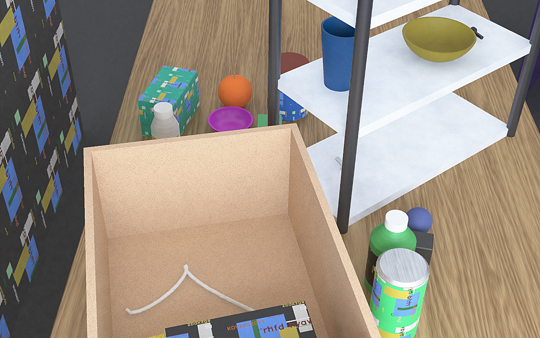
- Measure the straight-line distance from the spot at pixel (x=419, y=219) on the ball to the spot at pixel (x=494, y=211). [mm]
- ~151 millimeters
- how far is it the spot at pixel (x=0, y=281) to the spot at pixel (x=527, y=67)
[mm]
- ~1186 millimeters
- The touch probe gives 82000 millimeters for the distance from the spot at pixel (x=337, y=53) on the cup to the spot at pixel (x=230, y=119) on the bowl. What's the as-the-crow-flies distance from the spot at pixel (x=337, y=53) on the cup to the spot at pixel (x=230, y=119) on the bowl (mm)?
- Roughly 352 millimeters. The 82000 millimeters figure must have the wrong number or unit.
